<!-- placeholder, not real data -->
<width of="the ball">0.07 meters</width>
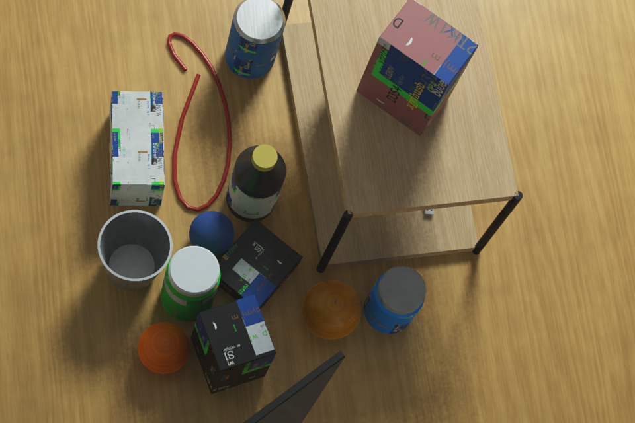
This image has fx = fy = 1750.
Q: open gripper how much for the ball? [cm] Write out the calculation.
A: Depth ≈ 218.1 cm
Edge pixels: (192, 222), (232, 240)
Apparent span = √((232 − 192)² + (240 − 222)²) = 44 px
Actual span = depth × apparent span / focal length = 218.1 × 44 / 1750 = 5.5 cm
